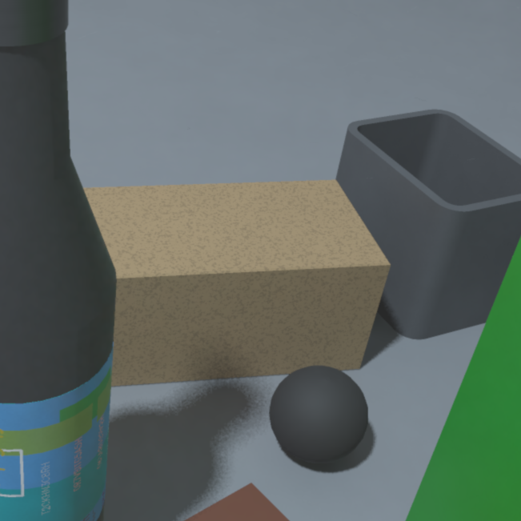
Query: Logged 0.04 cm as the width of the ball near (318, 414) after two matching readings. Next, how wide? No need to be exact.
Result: 0.04 cm can't be right. It looks like about 0.04 m.
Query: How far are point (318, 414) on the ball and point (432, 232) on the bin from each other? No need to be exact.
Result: 0.12 m
